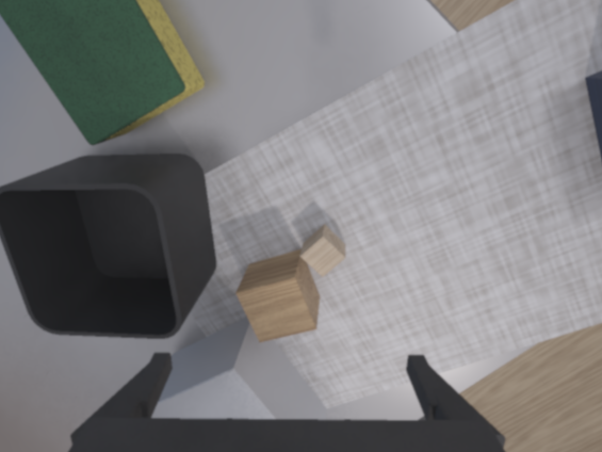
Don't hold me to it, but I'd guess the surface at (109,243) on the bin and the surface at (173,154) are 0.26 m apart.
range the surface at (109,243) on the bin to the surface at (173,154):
0.093 m
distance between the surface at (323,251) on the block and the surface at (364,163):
0.064 m
